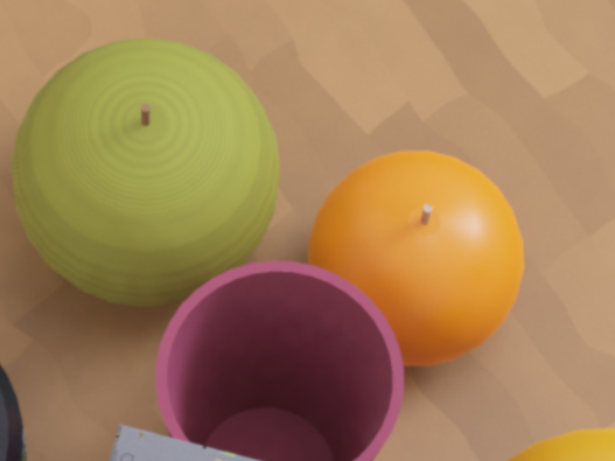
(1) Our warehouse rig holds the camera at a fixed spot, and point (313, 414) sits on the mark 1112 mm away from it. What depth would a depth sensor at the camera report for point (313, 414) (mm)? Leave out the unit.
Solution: 1112
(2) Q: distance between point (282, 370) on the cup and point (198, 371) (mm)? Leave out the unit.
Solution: 46
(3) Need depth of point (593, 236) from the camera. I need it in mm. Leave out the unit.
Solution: 1163
